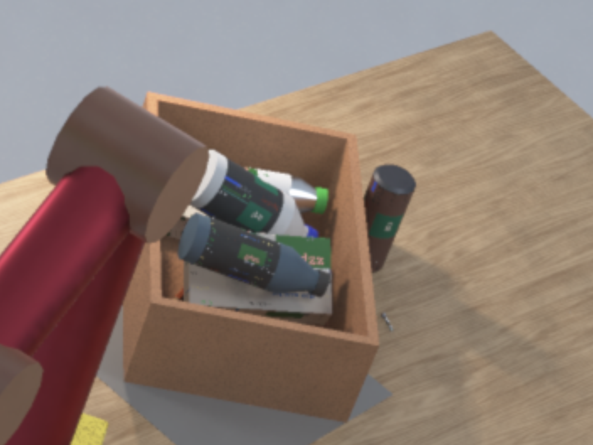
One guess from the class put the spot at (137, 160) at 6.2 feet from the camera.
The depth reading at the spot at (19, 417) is 8.3 feet.
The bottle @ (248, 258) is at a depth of 10.3 feet.
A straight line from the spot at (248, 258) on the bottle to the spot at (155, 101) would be 0.9 feet long.
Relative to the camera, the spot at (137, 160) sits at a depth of 8.4 feet.
